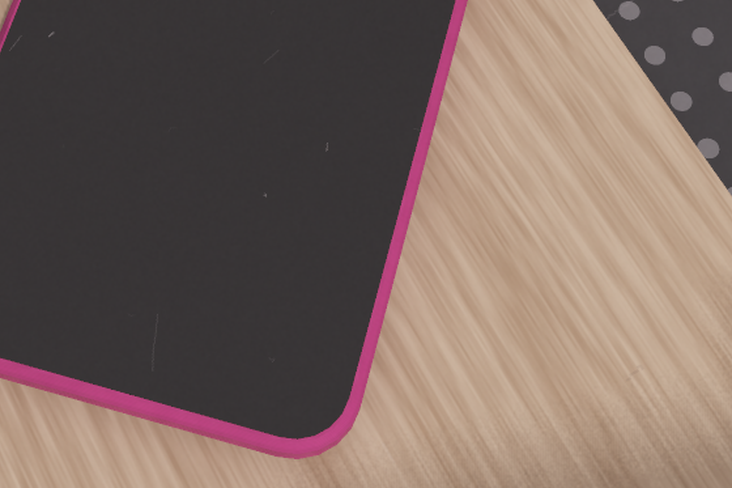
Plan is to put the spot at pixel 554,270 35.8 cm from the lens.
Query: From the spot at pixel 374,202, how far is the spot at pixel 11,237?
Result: 5.8 cm
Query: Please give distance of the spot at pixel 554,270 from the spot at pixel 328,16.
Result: 5.7 cm
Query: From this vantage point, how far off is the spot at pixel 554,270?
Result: 20.9 cm
